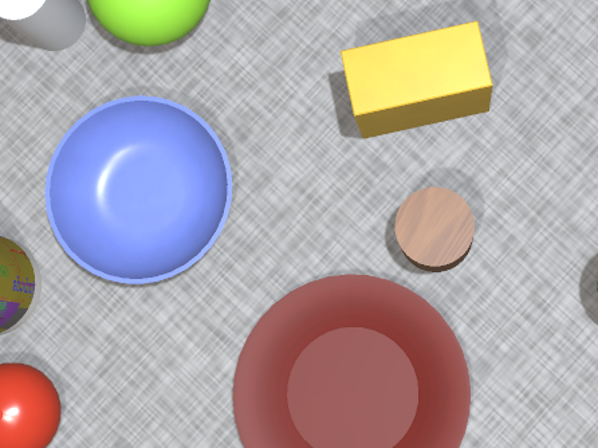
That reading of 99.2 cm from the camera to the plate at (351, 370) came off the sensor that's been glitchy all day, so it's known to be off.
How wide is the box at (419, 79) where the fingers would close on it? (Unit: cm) 8.3 cm
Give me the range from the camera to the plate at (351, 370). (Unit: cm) 89.3 cm
